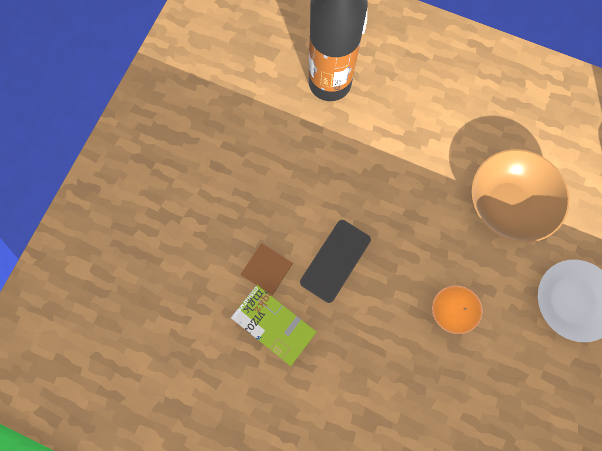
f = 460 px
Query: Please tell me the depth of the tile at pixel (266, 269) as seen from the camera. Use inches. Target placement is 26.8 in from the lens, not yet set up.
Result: 33.3 in.
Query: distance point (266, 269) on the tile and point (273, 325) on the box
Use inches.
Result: 4.6 in.
